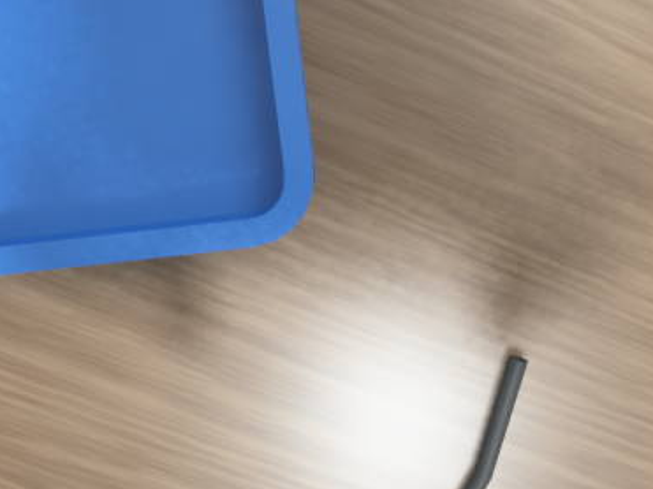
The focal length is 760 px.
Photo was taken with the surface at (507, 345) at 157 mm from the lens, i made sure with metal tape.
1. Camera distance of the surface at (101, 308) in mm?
About 156 mm.
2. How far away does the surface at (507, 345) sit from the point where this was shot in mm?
157 mm.
